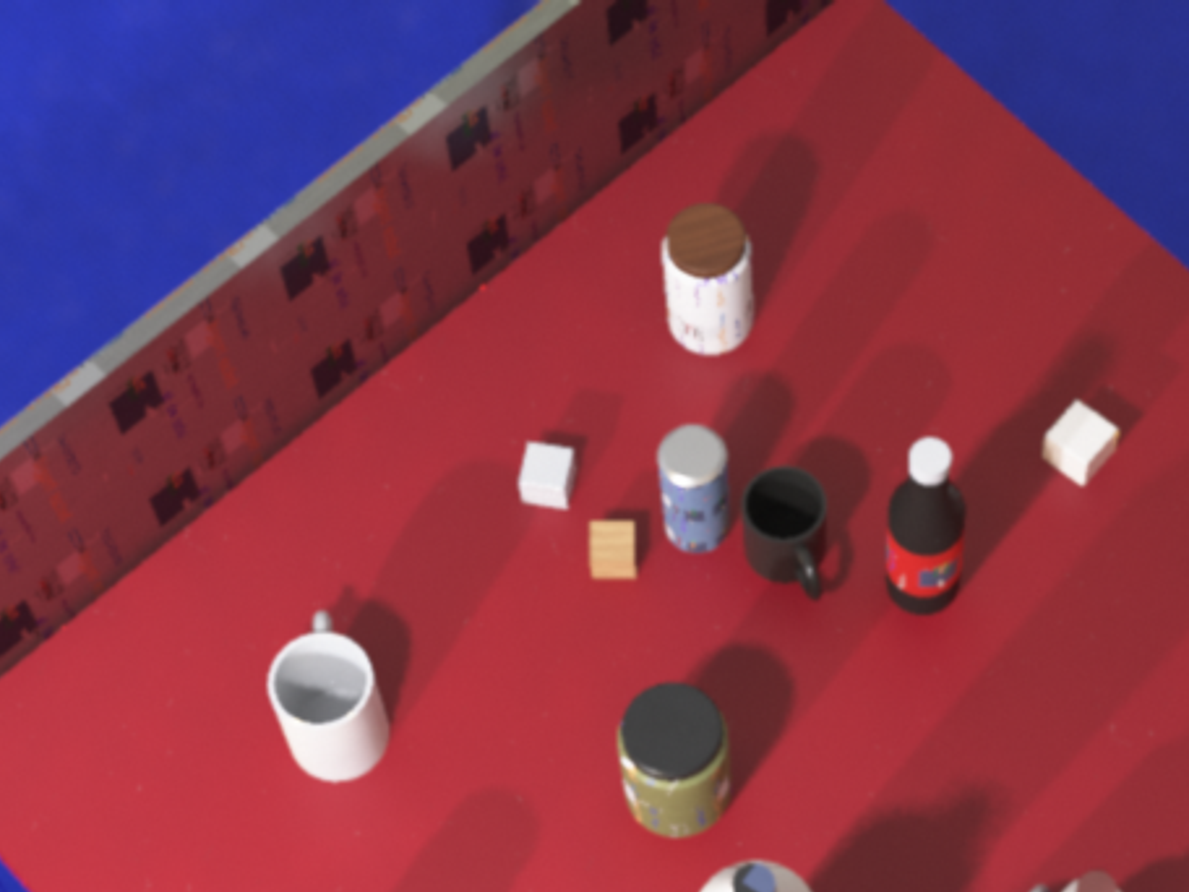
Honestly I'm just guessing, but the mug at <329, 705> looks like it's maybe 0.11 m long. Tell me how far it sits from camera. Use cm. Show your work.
Real size ≈ 12.2 cm
Edge pixels: (303, 637), (358, 775)
Size in pixels = sqrt((358 - 303)^2 + (775 - 637)^2) = 149 px
Focal length ≈ 3470 px
Depth = focal length * real size / size in pixels = 3470 * 12.2 / 149 = 284.1 cm
